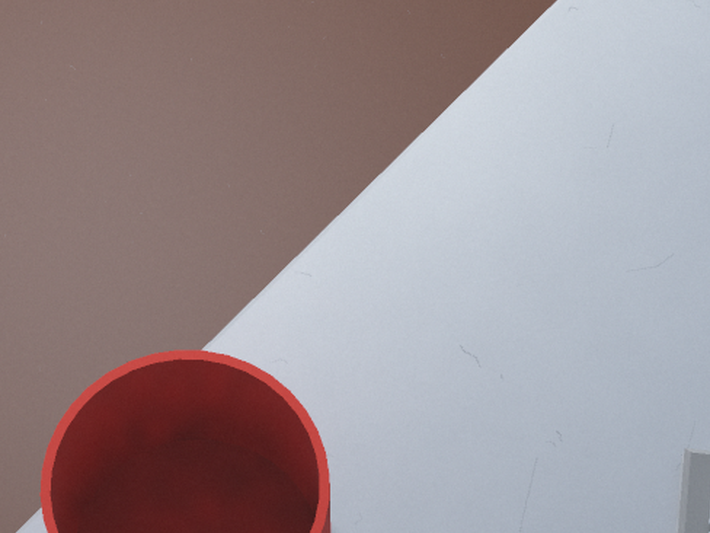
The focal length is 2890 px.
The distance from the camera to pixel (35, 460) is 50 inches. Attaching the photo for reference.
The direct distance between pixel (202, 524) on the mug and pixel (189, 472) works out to 0.5 inches.
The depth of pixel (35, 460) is 50 inches.
